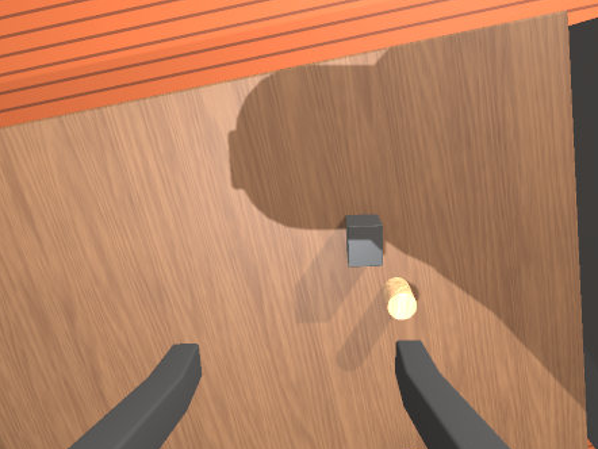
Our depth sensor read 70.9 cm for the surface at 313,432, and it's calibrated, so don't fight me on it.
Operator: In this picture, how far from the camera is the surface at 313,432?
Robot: It's 70.9 cm.
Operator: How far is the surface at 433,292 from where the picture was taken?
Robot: Depth: 63.8 cm.
